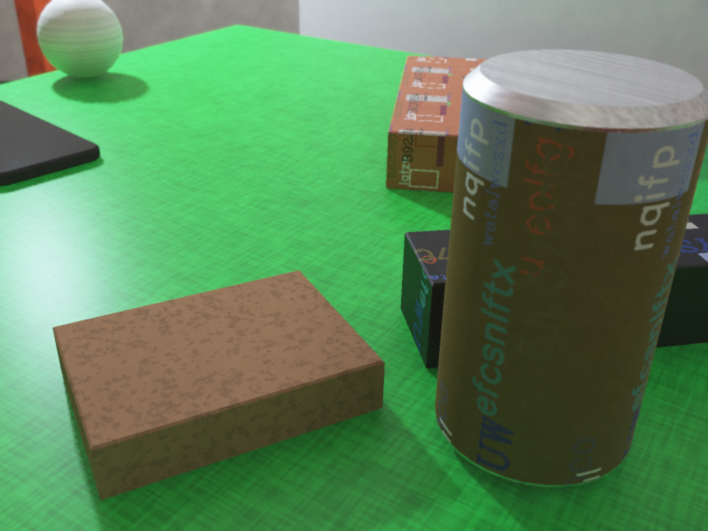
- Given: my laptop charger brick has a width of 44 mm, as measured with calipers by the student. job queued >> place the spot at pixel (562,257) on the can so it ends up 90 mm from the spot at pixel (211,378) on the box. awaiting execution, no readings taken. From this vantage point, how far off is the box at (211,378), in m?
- ~0.25 metres
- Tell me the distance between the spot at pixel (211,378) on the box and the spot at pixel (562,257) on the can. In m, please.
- ~0.12 metres
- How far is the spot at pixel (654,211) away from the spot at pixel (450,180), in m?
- ~0.249 metres
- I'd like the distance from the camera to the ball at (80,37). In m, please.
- ~0.6 metres
